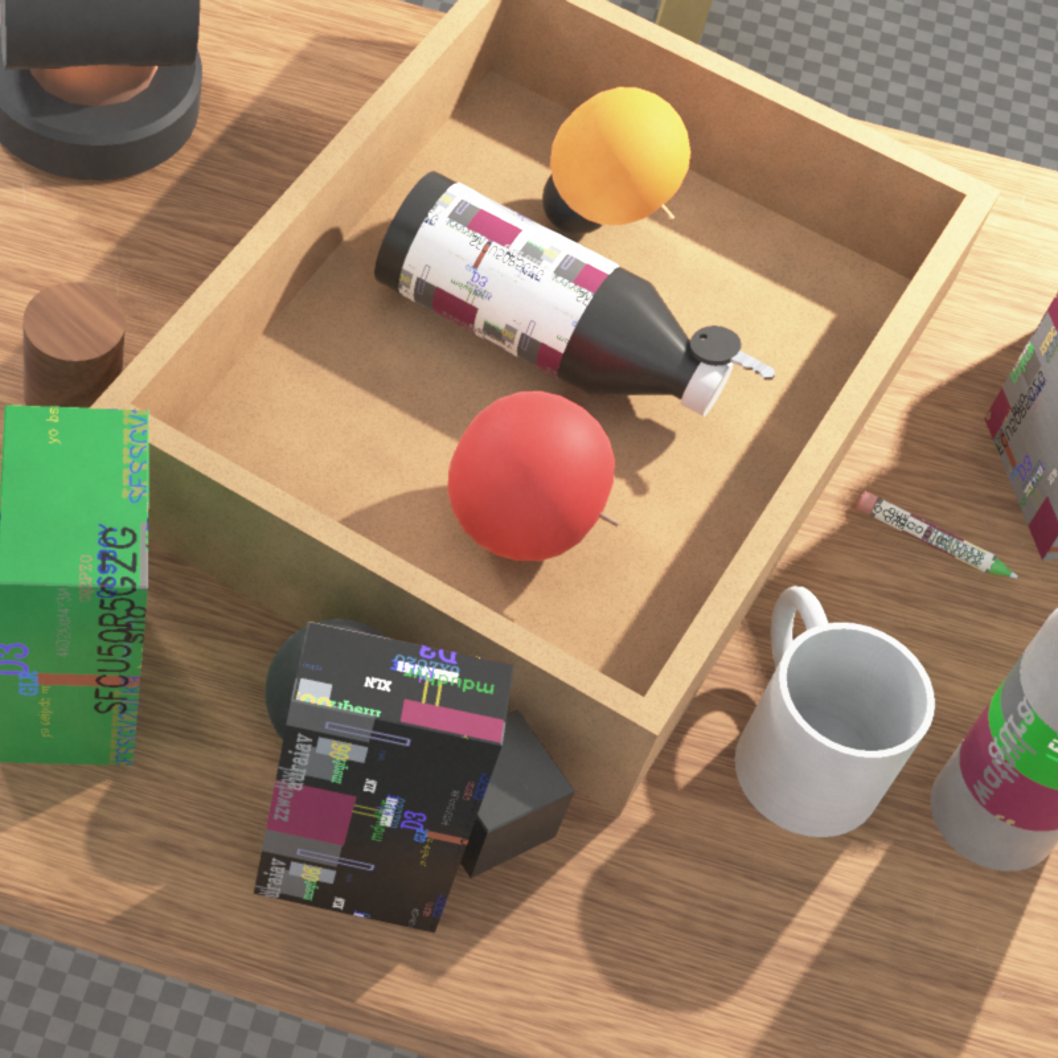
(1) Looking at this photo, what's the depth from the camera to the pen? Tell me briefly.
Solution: Looks like 44.4 in.
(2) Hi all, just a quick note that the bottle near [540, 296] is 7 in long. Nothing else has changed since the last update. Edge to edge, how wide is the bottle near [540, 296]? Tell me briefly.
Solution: 2.4 in wide.
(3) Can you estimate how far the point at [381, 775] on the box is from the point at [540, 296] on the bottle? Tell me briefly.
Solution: Straight line: 12.6 in.
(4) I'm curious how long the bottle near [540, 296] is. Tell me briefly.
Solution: 7 in end to end.
